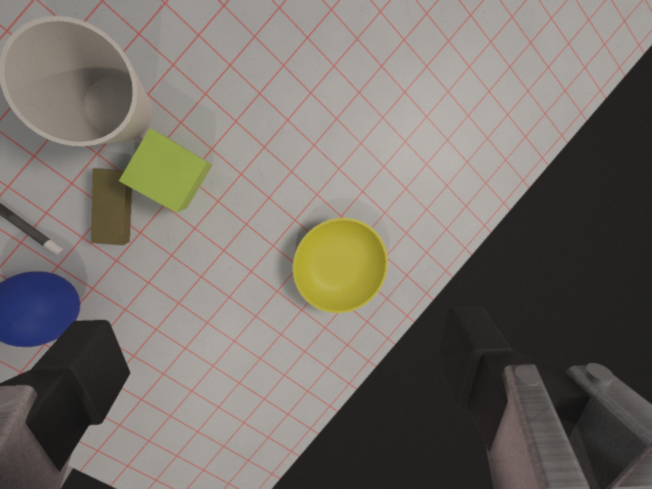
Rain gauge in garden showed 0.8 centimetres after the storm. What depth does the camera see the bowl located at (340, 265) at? 39.4 centimetres.
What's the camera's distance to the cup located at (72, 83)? 29.2 centimetres.
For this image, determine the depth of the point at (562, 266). 133.2 centimetres.
